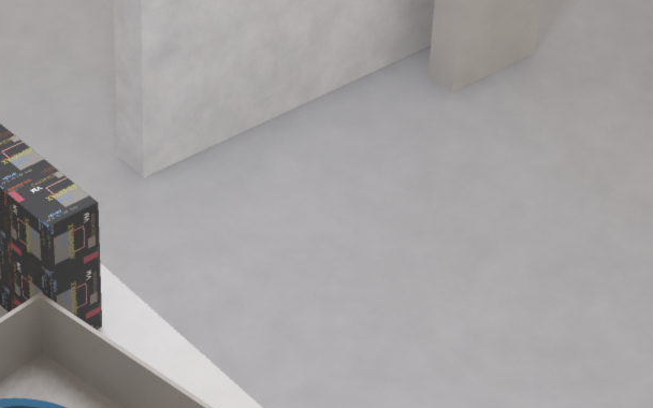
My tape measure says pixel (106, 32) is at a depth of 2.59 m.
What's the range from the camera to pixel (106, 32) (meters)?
2.59 m

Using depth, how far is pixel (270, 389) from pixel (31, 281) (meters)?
0.66 m

